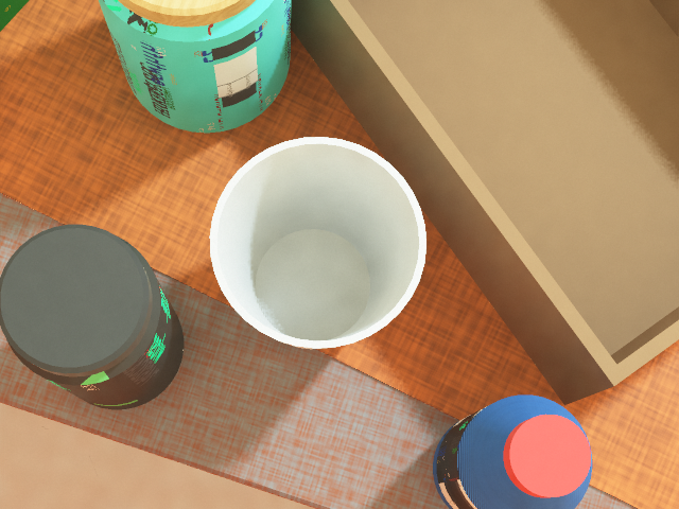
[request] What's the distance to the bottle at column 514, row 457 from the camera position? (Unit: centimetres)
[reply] 43.9
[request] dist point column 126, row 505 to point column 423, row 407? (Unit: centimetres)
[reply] 66.6
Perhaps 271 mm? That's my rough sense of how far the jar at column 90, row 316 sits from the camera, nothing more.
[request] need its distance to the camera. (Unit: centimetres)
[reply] 44.6
